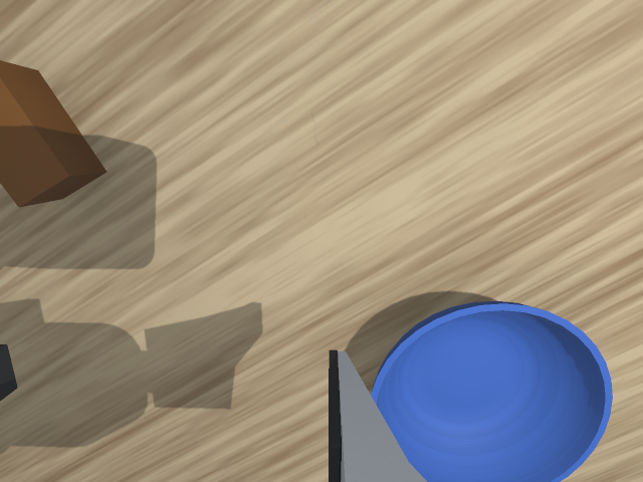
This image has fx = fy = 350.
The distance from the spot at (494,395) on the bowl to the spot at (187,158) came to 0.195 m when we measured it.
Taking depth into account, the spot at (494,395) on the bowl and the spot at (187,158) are 0.195 m apart.
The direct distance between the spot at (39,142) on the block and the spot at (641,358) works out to 0.296 m.
